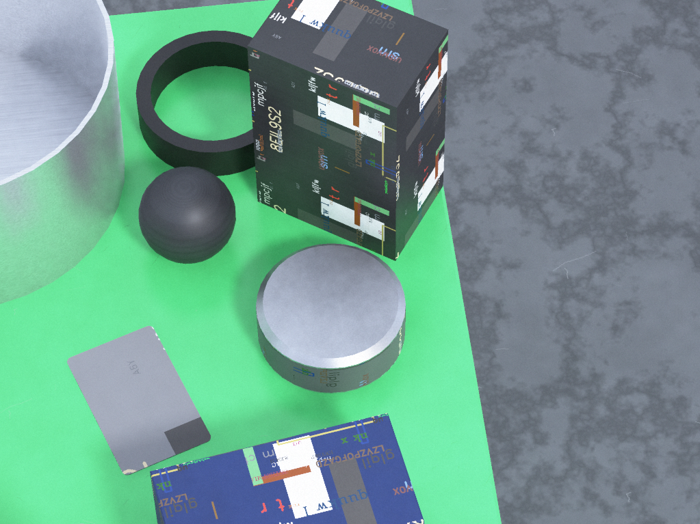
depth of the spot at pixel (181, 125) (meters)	1.6
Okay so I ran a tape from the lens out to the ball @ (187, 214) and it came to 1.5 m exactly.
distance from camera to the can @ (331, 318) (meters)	1.48
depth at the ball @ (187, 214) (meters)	1.5
